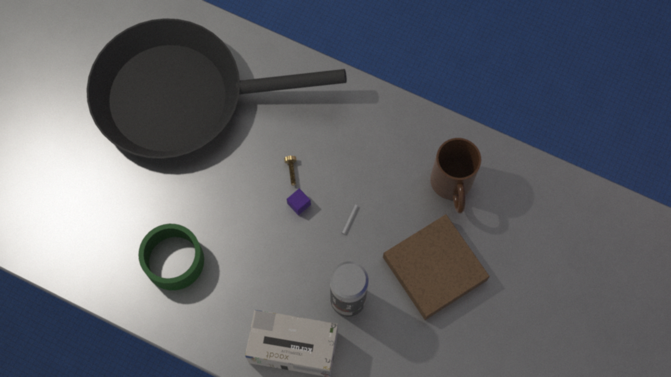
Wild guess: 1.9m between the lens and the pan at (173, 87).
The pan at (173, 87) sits 1.6m from the camera.
